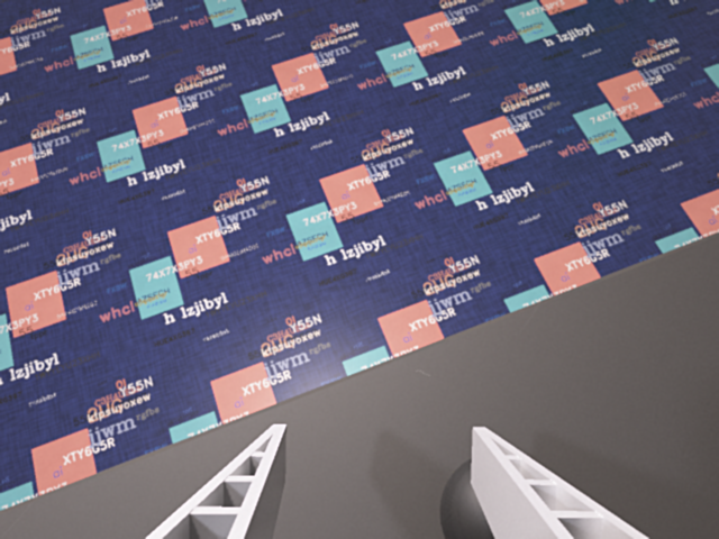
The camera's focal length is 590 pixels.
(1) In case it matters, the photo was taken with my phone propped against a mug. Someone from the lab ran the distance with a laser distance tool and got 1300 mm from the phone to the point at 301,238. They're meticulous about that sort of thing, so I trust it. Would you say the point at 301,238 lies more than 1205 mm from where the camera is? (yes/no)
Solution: Yes.
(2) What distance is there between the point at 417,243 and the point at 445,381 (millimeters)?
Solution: 1022 mm.
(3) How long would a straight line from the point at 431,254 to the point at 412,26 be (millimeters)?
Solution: 644 mm.
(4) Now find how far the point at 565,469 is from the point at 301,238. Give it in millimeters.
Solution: 1075 mm.
